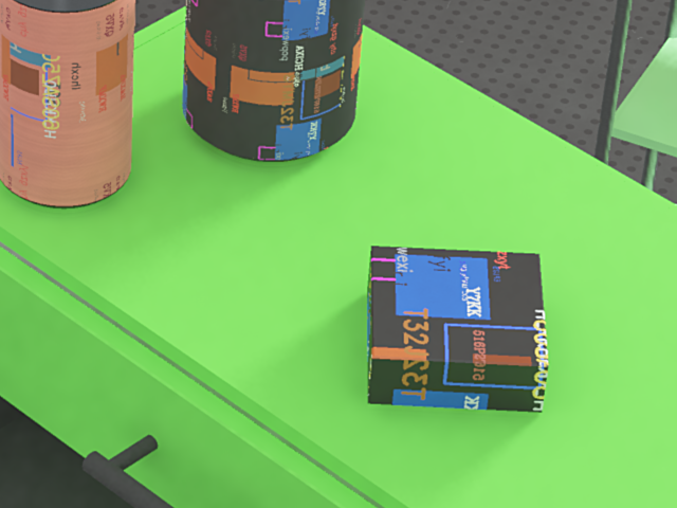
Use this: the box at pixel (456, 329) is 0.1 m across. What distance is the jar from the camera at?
1.82 m

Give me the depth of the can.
1.79 m

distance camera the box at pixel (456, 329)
1.72 m

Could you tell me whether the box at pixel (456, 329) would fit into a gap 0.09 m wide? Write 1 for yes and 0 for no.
0

